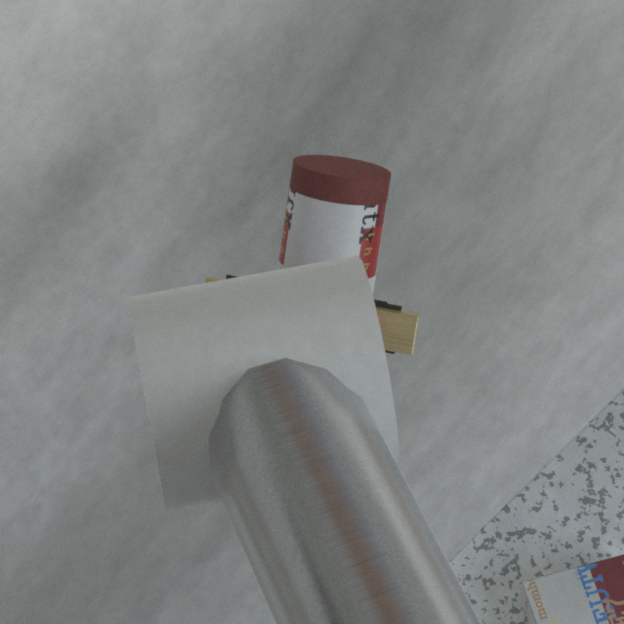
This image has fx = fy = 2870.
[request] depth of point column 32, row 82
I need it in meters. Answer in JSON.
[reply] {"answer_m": 1.61}
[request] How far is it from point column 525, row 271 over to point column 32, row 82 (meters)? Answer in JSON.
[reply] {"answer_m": 0.9}
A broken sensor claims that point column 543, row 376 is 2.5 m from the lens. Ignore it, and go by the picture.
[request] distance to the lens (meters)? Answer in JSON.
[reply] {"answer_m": 2.66}
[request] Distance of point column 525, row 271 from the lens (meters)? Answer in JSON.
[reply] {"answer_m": 2.44}
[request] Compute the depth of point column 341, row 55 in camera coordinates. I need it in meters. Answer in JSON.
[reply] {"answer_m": 1.9}
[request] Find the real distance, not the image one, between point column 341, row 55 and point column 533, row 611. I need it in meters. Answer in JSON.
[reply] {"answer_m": 0.39}
